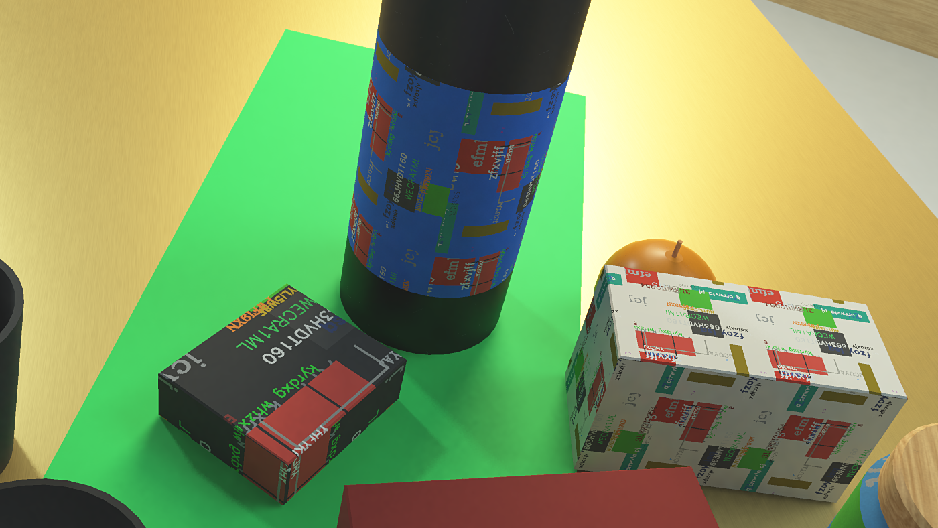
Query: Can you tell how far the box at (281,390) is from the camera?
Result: approximately 0.442 m
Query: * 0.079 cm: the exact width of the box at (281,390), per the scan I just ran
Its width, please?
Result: 0.079 cm can't be right. It looks like about 0.079 m.
